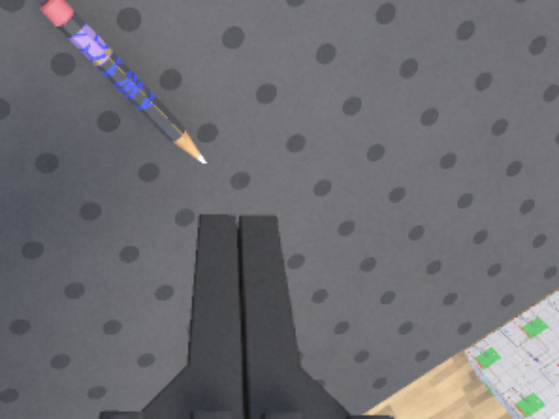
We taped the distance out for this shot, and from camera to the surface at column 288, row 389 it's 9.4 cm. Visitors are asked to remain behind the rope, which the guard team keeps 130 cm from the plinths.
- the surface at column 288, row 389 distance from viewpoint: 9.4 cm
